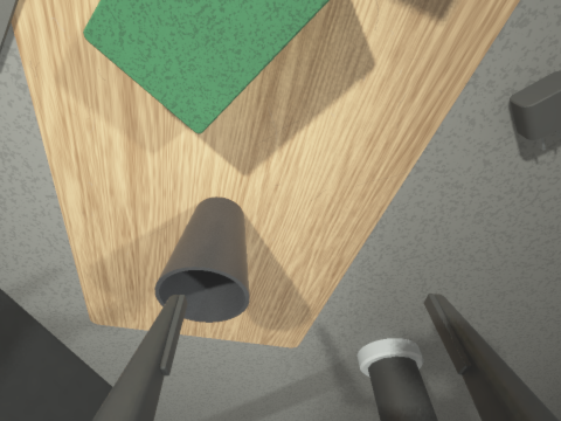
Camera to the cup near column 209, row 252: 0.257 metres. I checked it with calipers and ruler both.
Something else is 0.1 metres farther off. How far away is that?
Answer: 0.357 metres.
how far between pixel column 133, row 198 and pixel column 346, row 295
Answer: Approximately 0.341 metres.
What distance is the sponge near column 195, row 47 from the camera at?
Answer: Approximately 0.195 metres.
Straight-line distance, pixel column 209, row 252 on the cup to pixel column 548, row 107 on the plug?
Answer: Approximately 0.316 metres.
